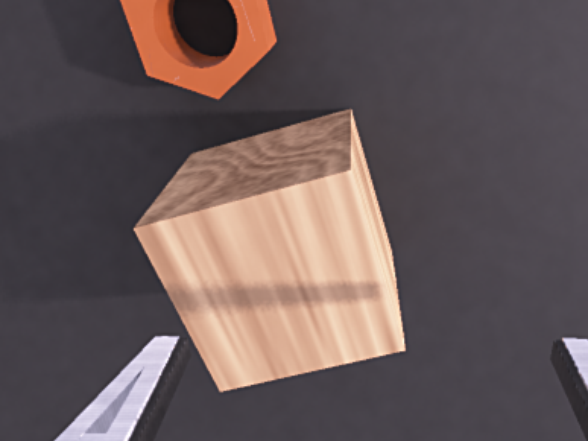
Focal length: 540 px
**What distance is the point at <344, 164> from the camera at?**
Roughly 4.7 inches

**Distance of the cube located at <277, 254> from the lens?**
Roughly 5 inches

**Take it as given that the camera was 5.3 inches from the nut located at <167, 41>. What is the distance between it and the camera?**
5.3 inches

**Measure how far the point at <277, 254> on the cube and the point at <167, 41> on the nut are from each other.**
Roughly 2.3 inches

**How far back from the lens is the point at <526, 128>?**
Roughly 5.7 inches

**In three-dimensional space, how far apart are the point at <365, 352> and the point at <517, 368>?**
Roughly 3.4 inches

